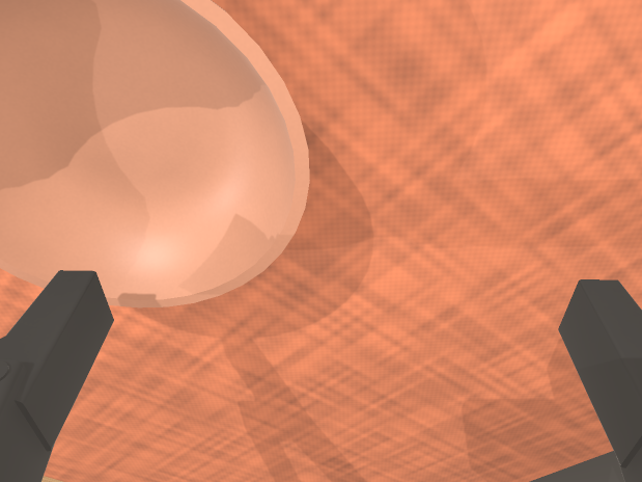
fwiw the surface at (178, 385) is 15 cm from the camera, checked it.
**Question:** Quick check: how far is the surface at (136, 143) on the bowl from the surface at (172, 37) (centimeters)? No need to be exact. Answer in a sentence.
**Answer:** I get 2 cm.

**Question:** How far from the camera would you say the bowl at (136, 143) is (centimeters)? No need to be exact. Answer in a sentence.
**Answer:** The camera is 9 cm from the bowl at (136, 143).

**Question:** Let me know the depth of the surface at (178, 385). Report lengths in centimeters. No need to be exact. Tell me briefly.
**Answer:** 15 cm from the camera.

